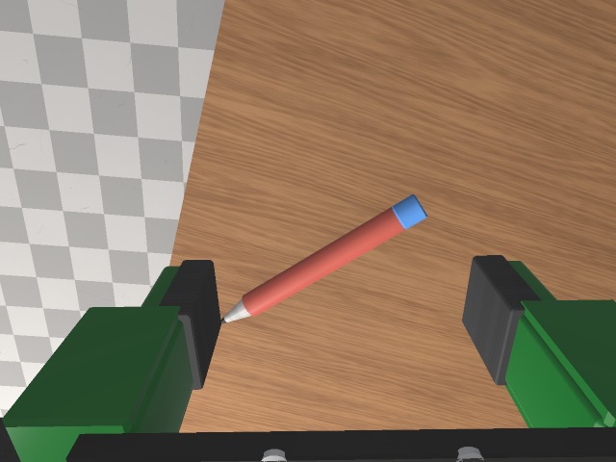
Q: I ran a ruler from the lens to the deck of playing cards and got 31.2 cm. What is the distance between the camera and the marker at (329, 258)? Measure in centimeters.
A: 24.7
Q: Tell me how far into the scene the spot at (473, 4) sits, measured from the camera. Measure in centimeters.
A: 20.5
